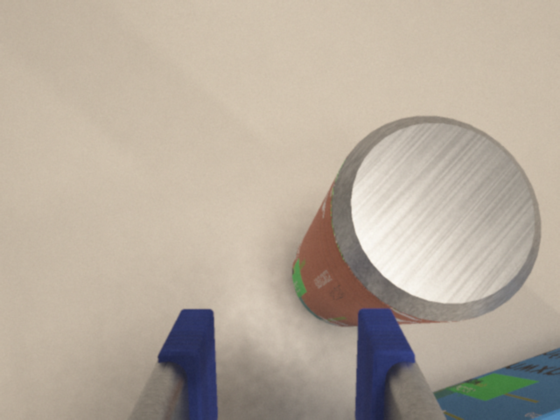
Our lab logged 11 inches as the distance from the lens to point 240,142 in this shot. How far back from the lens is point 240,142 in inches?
11 inches
